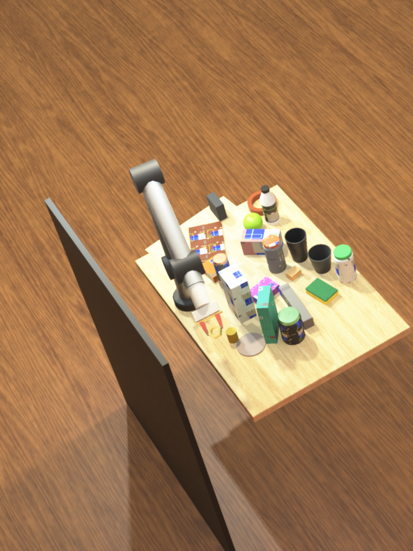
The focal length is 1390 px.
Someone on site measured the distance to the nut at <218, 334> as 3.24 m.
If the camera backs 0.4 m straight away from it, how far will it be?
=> 3.64 m
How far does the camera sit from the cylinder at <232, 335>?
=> 3.41 m
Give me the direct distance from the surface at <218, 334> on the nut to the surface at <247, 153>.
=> 1.52 m
